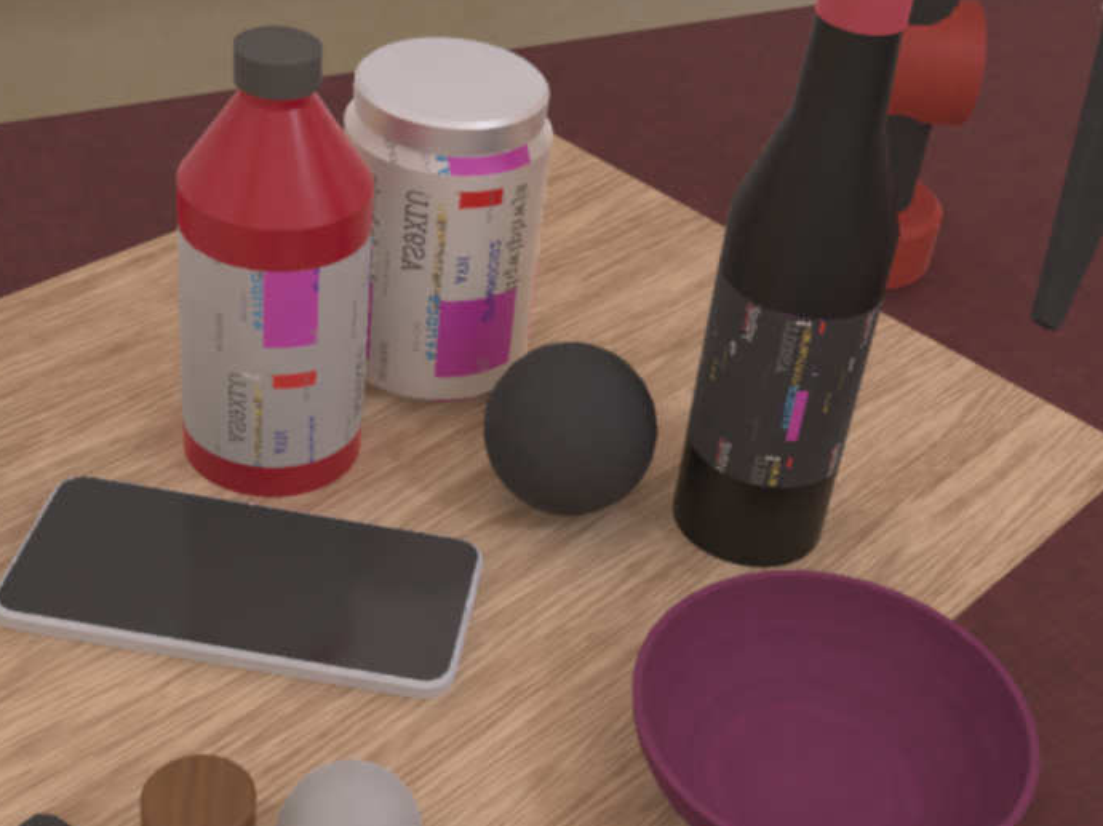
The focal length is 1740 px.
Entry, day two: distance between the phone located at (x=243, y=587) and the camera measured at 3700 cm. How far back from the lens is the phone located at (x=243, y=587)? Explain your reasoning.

3700 cm can't be right, so I'll go by the picture.
Physical size ≈ 16.0 cm
Opposite edges: (20, 547), (467, 623)
Apparent size = √((467 - 20)² + (623 - 547)²) = 453 px
Distance from the camera = focal length × physical size / apparent size = 1740 × 16.0 / 453 = 61.5 cm
